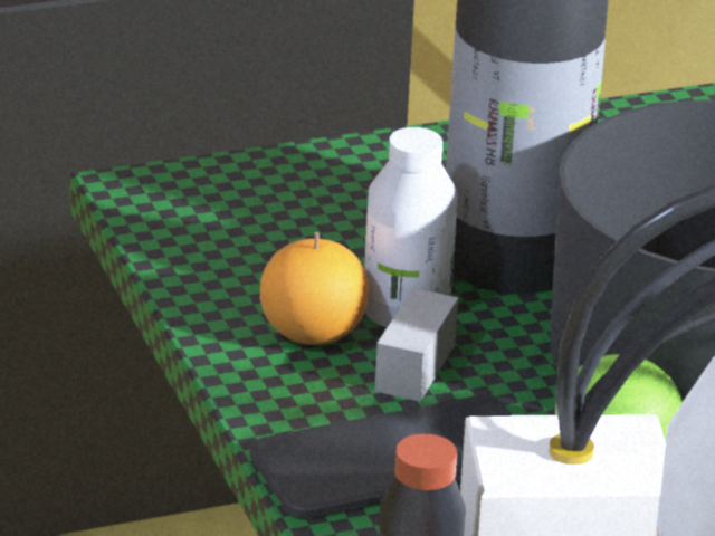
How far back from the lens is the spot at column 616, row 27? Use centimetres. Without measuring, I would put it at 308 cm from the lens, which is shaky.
around 428 cm
